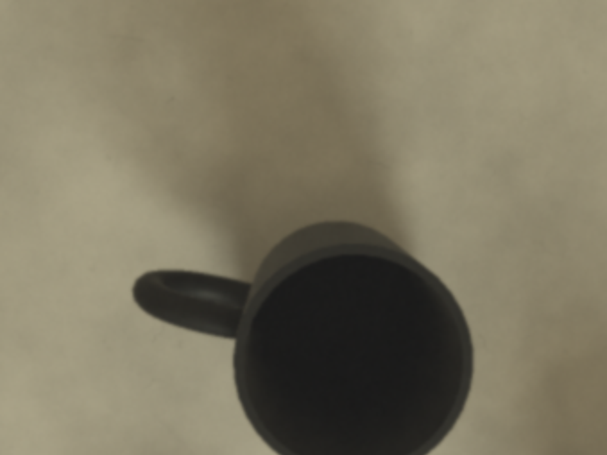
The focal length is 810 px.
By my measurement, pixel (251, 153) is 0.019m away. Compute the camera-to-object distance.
About 0.308m, going by the photo. Is 0.019m a typo?
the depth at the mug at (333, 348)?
~0.31m
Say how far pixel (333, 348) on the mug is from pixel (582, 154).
~0.12m
